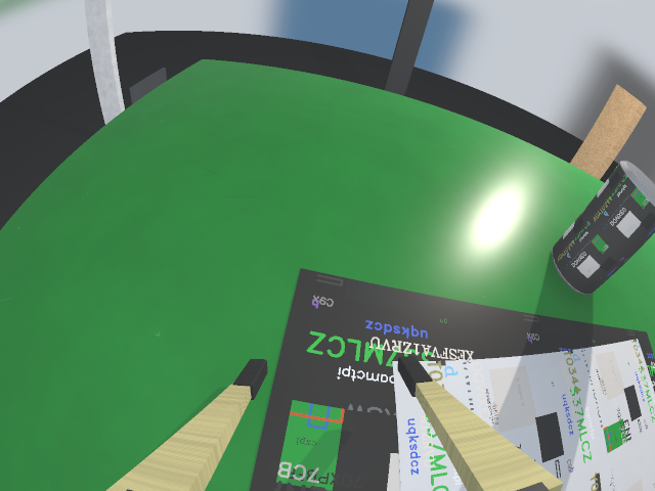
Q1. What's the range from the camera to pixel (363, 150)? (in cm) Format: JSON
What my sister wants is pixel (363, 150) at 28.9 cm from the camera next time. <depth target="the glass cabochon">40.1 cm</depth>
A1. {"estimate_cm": 31.2}

